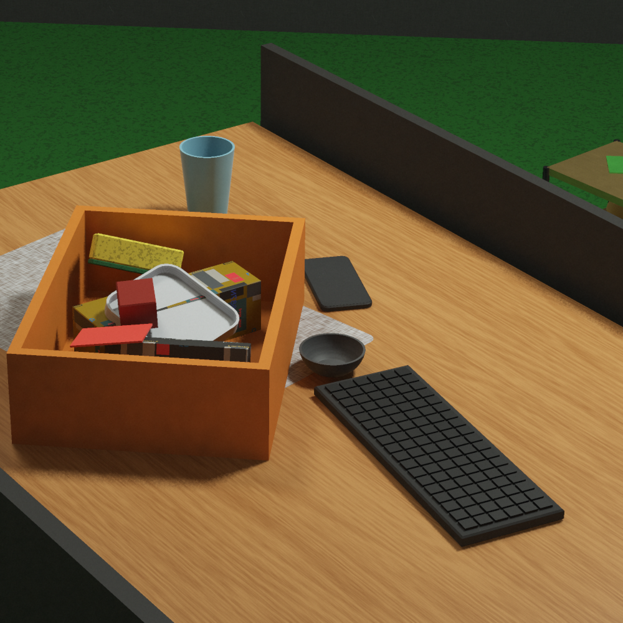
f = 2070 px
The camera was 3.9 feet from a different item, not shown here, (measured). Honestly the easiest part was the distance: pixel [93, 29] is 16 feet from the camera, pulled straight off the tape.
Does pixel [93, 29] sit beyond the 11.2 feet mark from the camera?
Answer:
Yes.
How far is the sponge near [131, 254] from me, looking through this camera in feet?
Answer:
6.7 feet.
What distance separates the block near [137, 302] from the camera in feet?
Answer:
6.4 feet.
